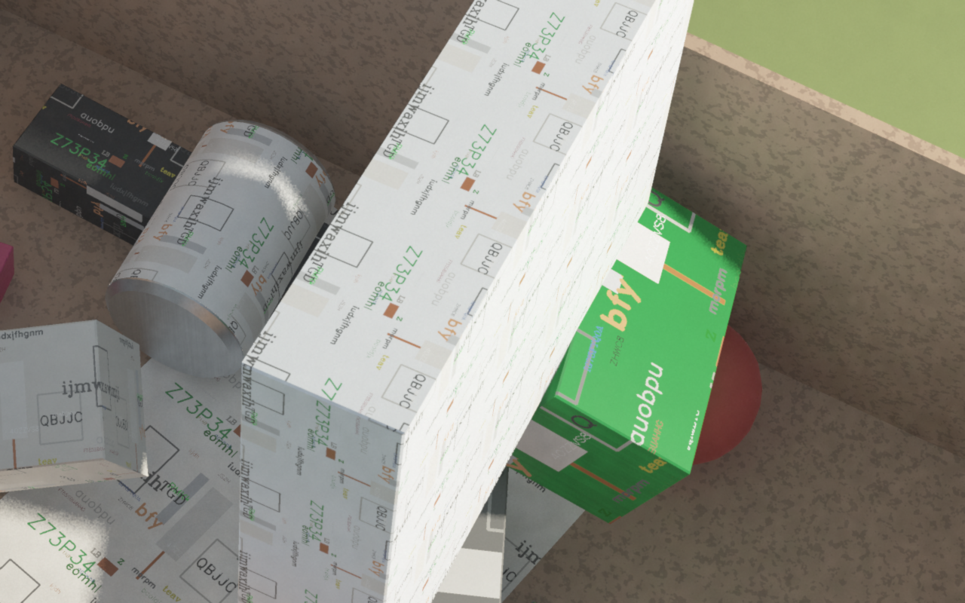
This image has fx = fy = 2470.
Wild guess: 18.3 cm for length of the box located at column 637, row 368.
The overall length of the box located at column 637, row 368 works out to 14.5 cm.
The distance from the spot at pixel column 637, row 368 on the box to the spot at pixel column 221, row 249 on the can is 21.7 cm.
